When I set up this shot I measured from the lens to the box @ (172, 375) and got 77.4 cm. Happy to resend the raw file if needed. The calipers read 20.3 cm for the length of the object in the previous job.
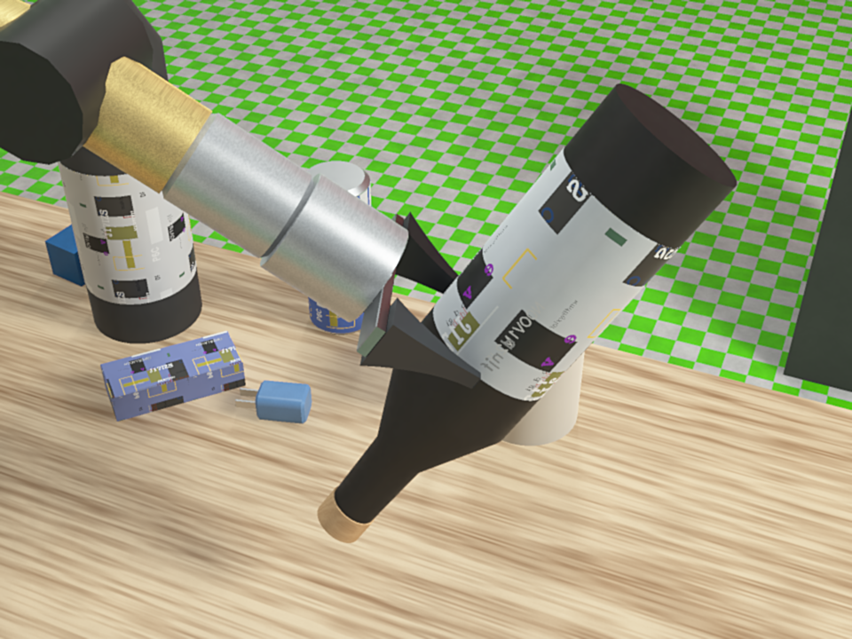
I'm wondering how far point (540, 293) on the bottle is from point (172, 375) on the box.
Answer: It comes to 34.5 cm.
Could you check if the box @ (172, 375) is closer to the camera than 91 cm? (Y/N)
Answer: Y
